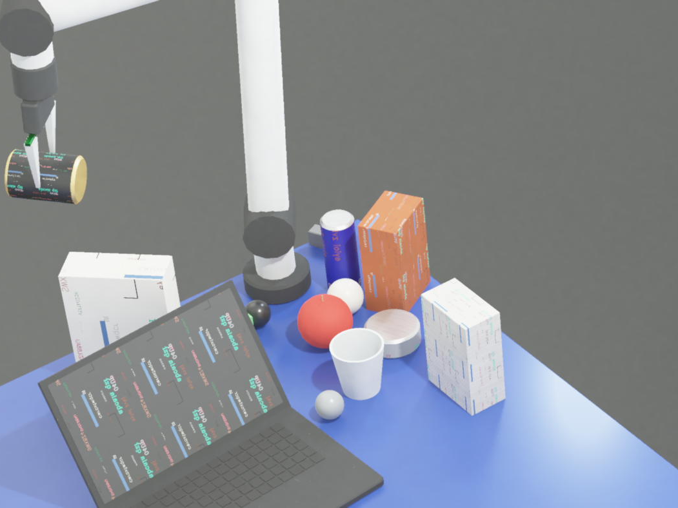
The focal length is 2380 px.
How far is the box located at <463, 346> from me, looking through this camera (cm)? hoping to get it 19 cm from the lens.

340

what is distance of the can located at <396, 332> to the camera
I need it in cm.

358

